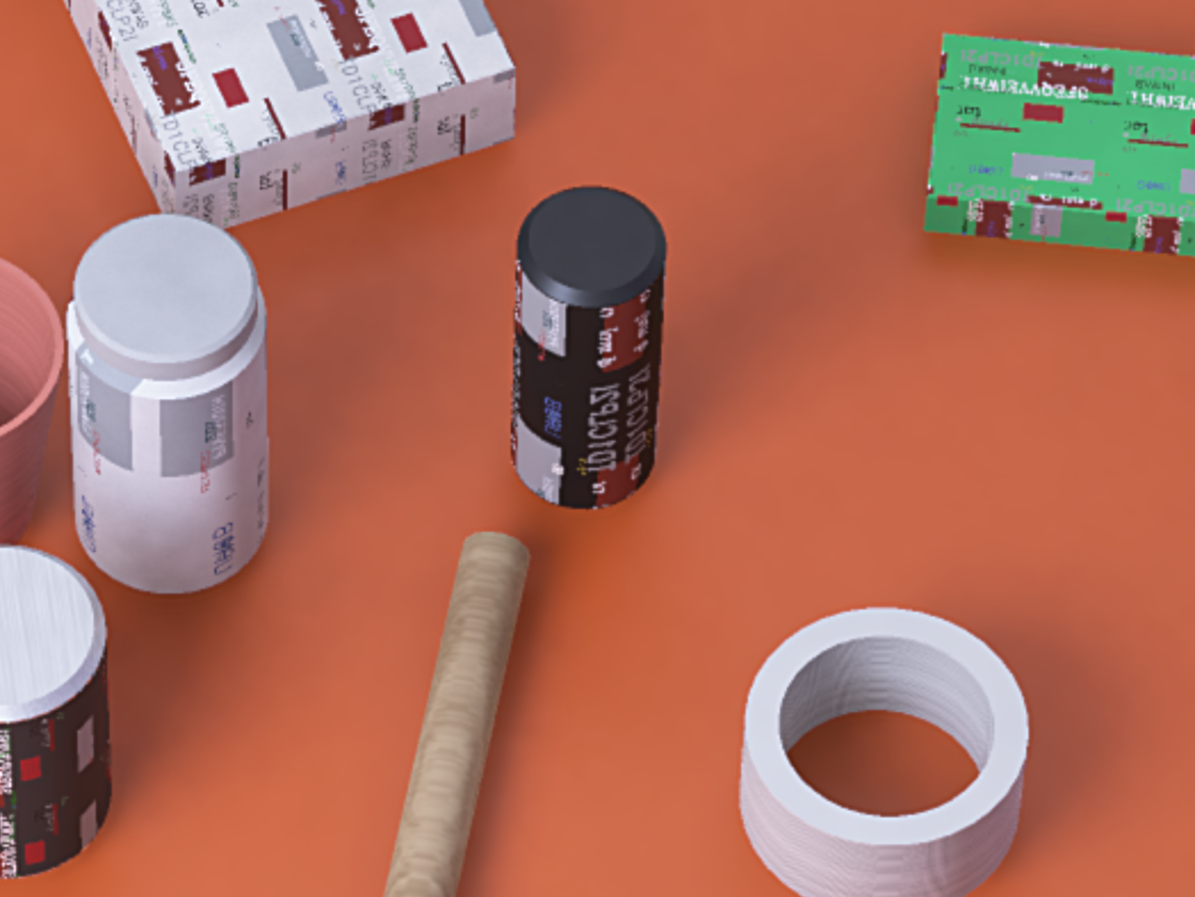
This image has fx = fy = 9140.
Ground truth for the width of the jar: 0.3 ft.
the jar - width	0.3 ft
